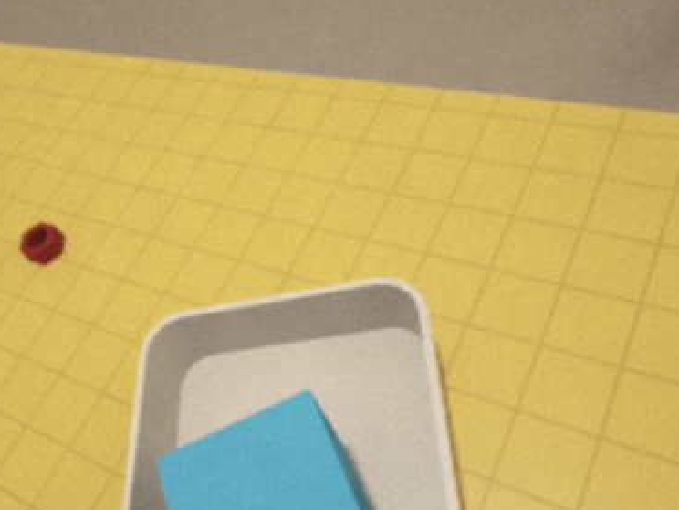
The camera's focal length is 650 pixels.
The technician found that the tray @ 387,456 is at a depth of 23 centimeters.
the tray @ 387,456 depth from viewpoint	23 centimeters
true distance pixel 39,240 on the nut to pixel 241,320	15.4 centimeters
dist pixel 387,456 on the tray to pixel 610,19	166.5 centimeters
